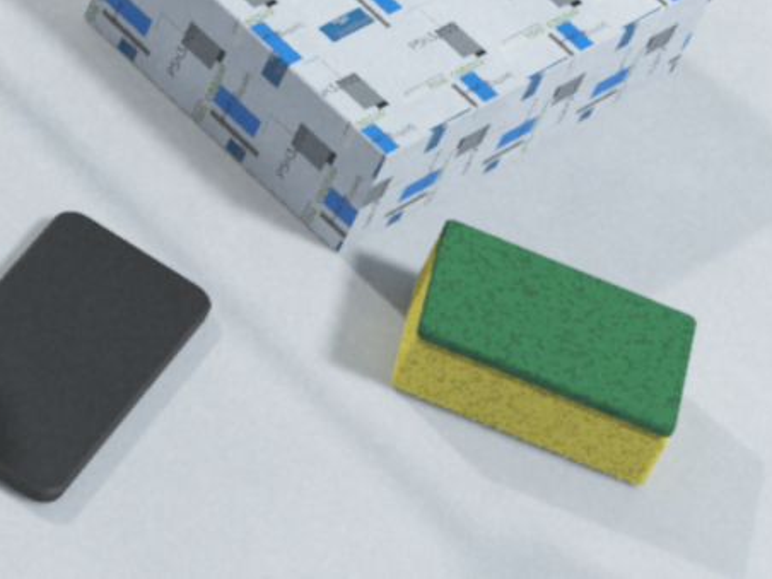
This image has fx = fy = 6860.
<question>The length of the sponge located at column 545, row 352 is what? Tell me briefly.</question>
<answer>Looks like 0.11m.</answer>
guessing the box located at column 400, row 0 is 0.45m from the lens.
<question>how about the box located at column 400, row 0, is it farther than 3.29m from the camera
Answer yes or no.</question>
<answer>No.</answer>
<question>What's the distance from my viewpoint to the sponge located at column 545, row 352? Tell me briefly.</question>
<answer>The sponge located at column 545, row 352 sits about 2.71m away.</answer>
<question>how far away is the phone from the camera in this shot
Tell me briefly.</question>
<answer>About 2.67m from the camera.</answer>
